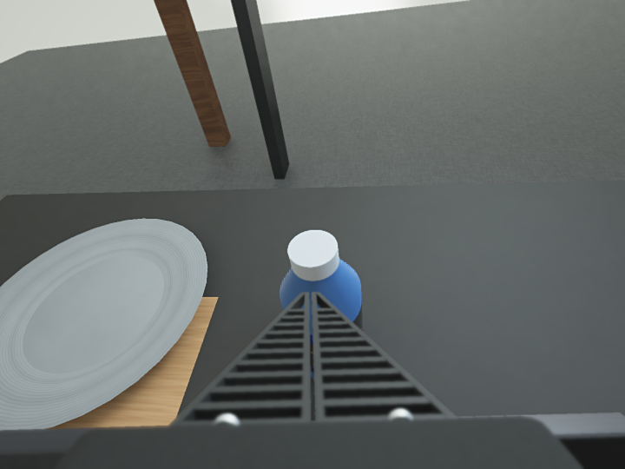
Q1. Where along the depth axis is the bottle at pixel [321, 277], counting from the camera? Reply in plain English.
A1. 196 millimeters from the camera.

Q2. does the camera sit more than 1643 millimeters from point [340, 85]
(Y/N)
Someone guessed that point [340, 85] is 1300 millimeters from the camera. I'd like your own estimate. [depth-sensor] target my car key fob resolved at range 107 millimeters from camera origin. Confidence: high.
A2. Y

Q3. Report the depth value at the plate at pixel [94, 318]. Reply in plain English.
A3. Looks like 345 millimeters.

